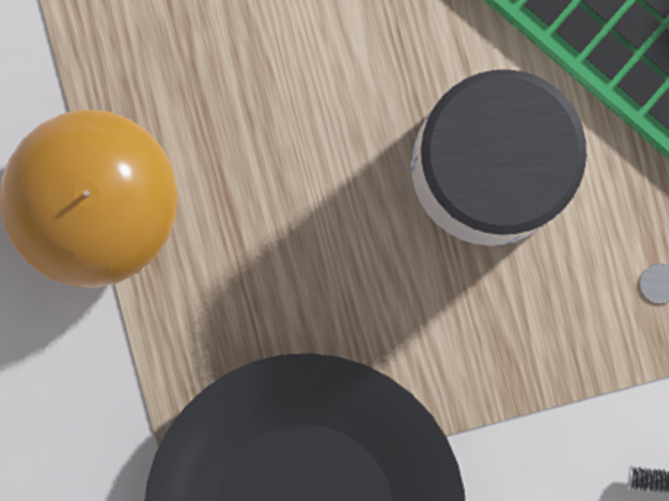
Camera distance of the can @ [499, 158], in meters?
2.16 m
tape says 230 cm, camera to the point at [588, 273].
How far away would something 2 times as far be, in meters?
4.6 m
